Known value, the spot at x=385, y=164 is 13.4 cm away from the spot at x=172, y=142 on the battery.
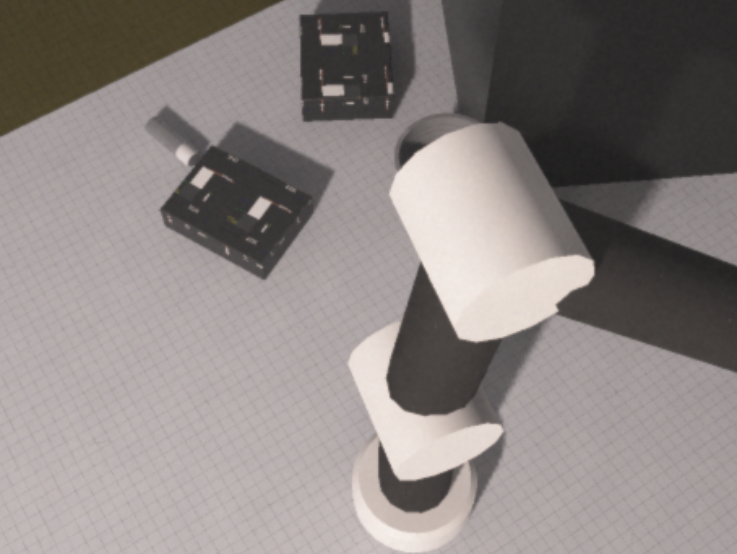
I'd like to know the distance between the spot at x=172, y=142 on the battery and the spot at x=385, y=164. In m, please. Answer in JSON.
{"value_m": 0.134}
